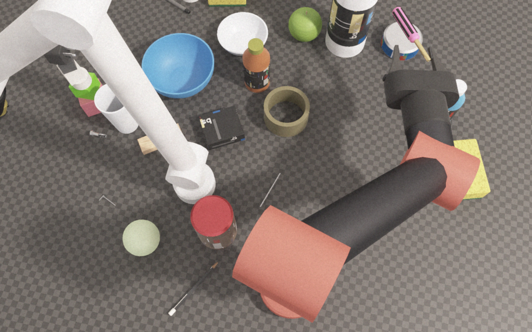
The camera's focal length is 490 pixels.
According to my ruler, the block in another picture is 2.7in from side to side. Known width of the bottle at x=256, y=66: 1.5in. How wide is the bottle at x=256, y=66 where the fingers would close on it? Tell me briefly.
Measured across, the bottle at x=256, y=66 comes to 1.5in.
